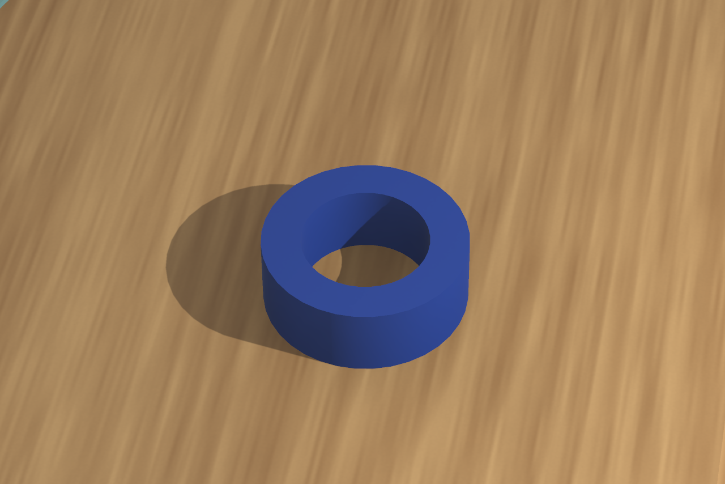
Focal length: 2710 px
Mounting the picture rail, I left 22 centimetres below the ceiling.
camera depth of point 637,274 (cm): 68.4
